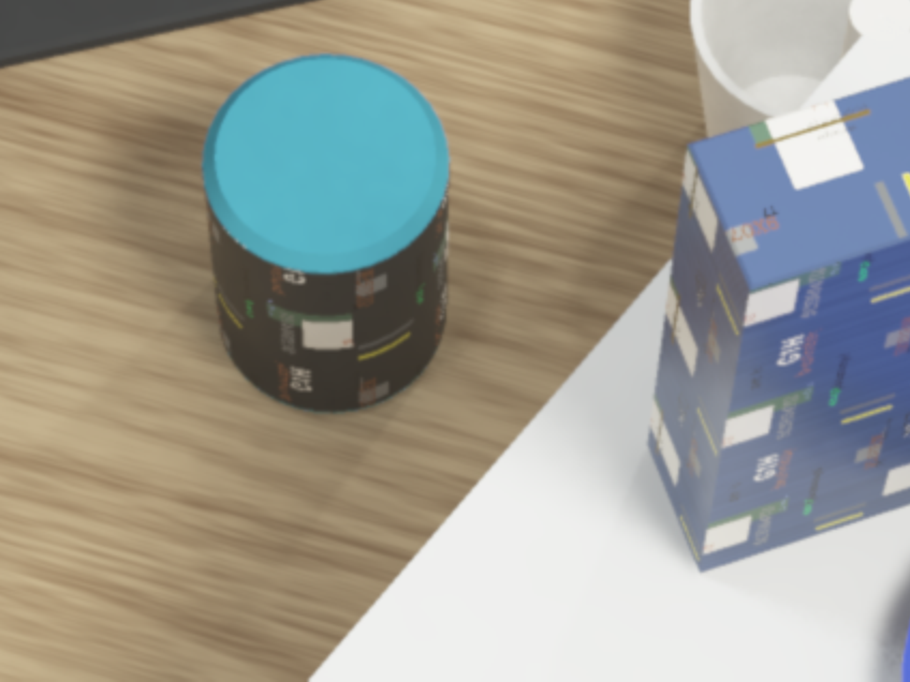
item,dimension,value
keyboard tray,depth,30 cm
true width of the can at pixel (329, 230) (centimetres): 7.2
